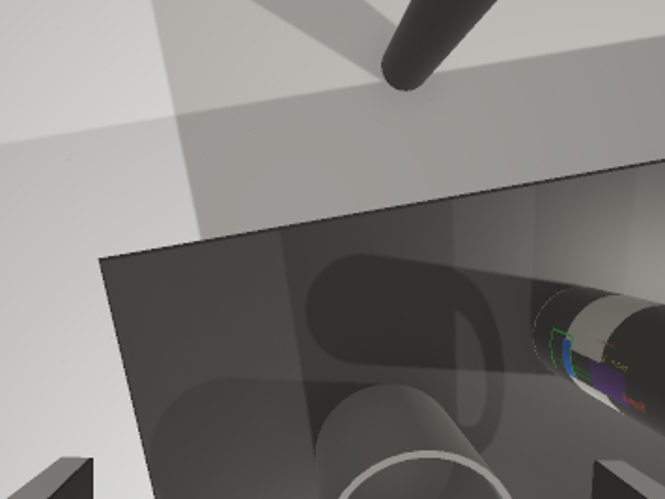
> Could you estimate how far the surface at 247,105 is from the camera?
Looks like 946 mm.
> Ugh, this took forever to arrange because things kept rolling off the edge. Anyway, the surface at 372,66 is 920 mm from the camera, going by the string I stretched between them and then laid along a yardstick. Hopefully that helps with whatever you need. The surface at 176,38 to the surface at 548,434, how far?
It comes to 858 mm.
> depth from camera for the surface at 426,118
The camera is 931 mm from the surface at 426,118.
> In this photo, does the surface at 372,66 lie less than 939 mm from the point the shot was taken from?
Yep
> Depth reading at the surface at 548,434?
That's 282 mm.
